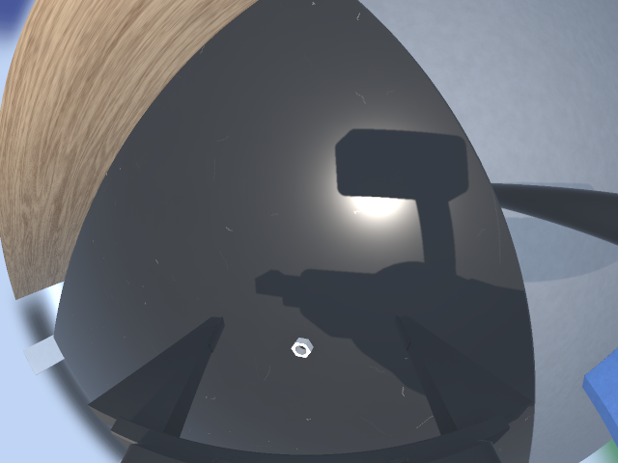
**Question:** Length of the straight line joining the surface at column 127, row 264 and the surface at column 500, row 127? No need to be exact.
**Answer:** They're about 124 cm apart.

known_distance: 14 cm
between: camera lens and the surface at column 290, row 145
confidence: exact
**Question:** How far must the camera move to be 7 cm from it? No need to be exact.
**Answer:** That comes to 7 cm.

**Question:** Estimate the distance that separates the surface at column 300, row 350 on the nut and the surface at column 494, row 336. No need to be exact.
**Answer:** Straight line: 14 cm.

